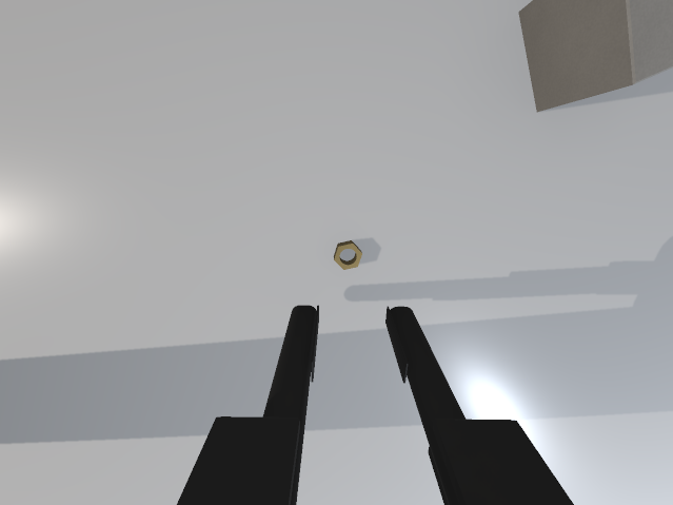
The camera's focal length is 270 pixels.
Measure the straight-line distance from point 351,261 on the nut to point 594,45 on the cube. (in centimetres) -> 12.2 cm
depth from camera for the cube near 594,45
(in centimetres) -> 9.3 cm
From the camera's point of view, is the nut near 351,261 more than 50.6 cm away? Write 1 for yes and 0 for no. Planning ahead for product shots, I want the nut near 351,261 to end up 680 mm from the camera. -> 0
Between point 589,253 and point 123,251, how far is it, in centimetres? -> 24.9 cm
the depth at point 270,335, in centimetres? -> 15.5 cm
